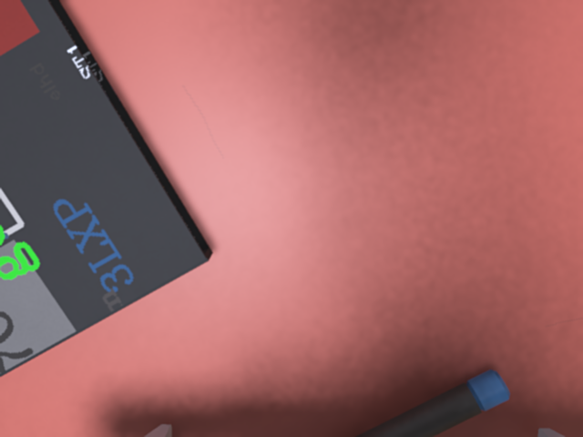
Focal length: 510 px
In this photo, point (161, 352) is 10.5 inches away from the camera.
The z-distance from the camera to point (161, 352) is 10.5 inches.
